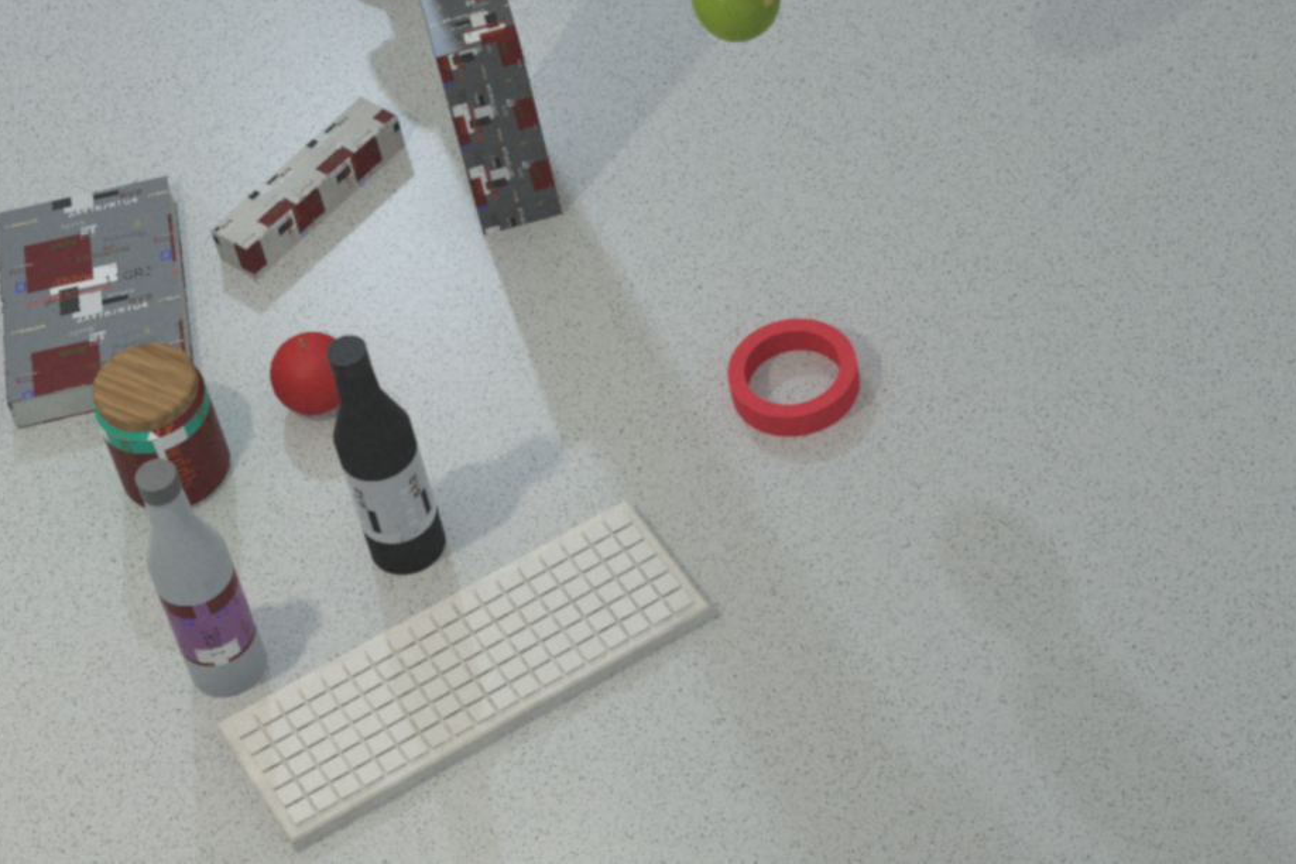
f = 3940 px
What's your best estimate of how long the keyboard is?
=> 1.2 ft
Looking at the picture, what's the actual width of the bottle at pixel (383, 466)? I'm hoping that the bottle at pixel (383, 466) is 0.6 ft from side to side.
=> 0.2 ft
